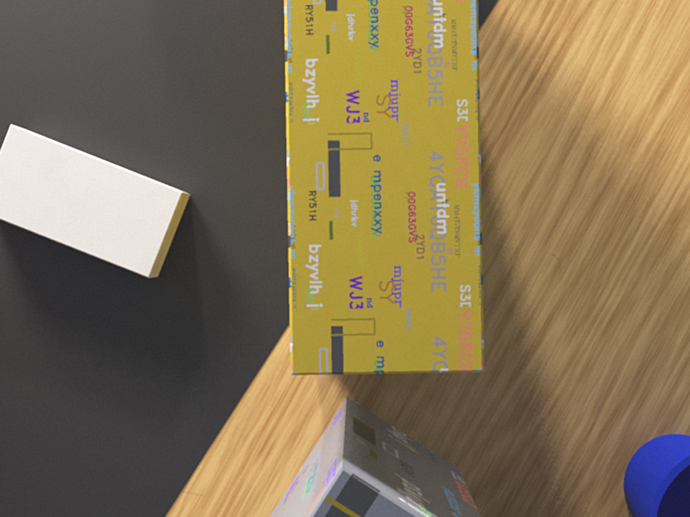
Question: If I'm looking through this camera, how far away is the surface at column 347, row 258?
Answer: 48 centimetres

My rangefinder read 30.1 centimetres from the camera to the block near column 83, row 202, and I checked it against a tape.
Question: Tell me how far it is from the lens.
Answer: 30.1 centimetres

